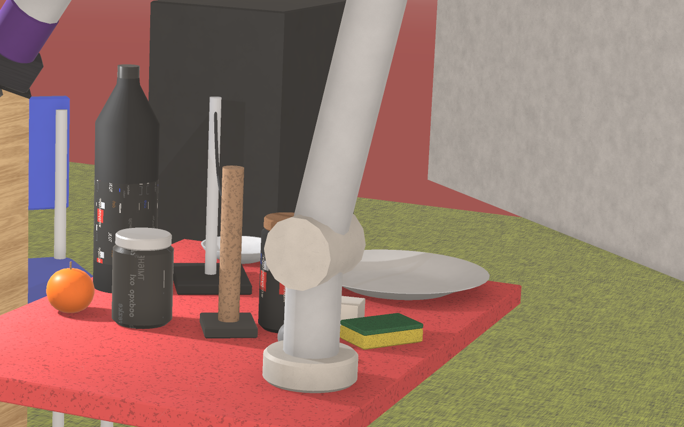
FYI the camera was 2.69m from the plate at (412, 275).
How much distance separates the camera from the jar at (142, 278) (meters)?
2.32m
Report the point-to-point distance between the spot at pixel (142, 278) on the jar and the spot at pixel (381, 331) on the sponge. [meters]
0.33m
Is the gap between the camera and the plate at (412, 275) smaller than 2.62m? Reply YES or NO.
NO
